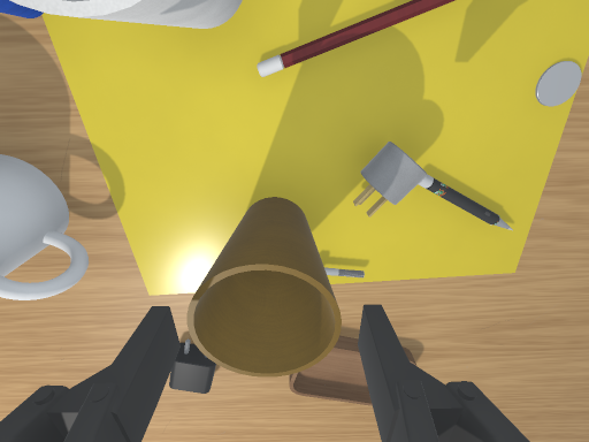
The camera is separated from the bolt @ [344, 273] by 23.2 centimetres.
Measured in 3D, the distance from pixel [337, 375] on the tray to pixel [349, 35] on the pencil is 29.9 centimetres.
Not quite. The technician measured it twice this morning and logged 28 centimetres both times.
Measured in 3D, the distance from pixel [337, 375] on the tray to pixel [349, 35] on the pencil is 28 centimetres.
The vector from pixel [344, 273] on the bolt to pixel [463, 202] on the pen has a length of 9.4 centimetres.
